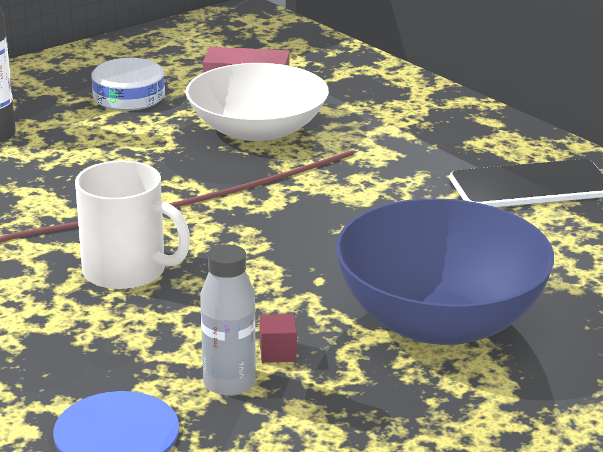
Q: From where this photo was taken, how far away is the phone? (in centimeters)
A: 145.8
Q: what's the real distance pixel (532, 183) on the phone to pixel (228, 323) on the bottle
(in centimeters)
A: 47.5
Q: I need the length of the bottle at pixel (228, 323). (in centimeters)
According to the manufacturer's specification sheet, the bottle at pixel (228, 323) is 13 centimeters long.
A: 13
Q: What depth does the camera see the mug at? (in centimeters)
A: 129.9
